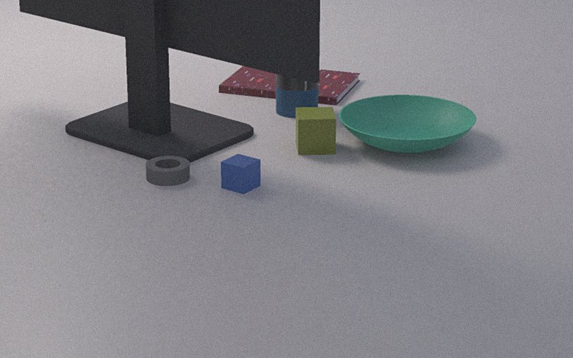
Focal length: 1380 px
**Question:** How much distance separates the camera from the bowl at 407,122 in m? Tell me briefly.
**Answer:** Estimated at 1.89 meters.

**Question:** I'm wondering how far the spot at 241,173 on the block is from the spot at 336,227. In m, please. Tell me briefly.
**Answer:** Around 0.15 meters, point to point.

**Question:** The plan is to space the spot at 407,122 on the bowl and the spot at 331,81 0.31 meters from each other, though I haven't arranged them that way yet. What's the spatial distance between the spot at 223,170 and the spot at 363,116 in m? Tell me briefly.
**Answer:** My estimate is 0.28 meters.

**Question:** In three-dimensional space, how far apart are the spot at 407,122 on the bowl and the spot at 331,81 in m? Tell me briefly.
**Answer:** Roughly 0.2 meters in a straight line.

